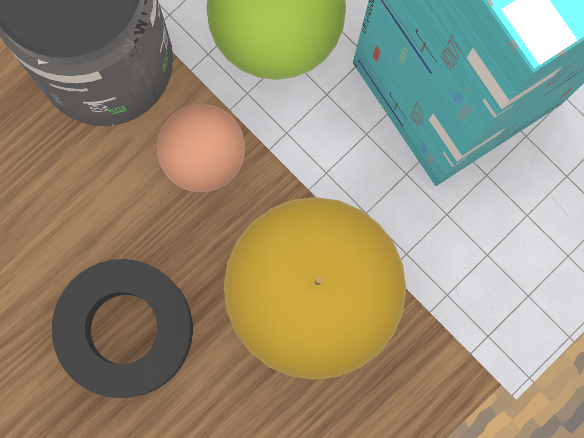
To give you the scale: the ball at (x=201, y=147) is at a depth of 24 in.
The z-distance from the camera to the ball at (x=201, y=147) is 24 in.
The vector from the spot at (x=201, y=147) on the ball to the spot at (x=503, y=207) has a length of 6.4 in.
